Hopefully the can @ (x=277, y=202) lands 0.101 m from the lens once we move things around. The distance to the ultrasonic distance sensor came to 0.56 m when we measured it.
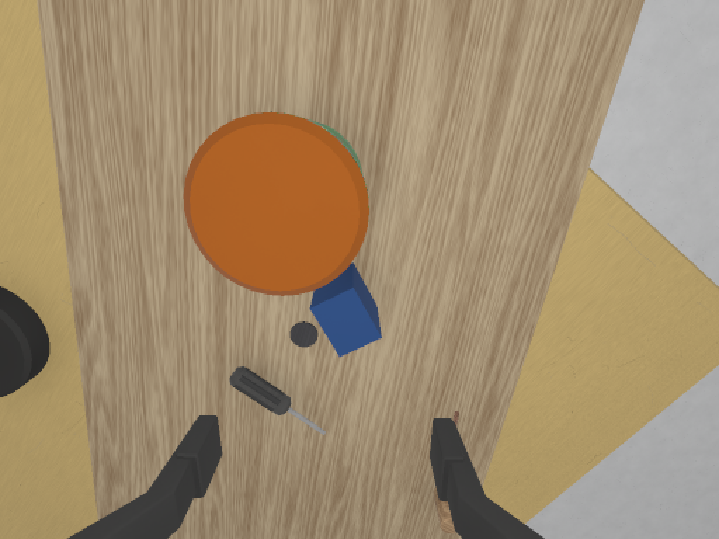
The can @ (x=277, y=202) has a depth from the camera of 0.149 m.
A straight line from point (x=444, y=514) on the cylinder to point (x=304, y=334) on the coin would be 0.195 m long.
